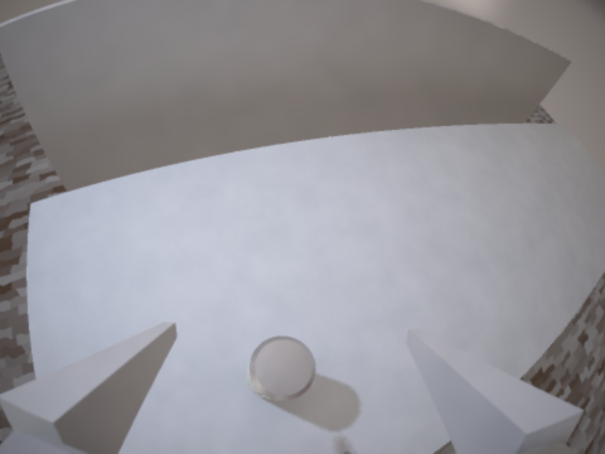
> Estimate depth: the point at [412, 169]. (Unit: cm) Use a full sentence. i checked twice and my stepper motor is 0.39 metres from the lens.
The distance from the camera to the point at [412, 169] is 57.1 centimetres.
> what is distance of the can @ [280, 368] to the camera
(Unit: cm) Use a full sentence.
The can @ [280, 368] is at a depth of 22.5 centimetres.
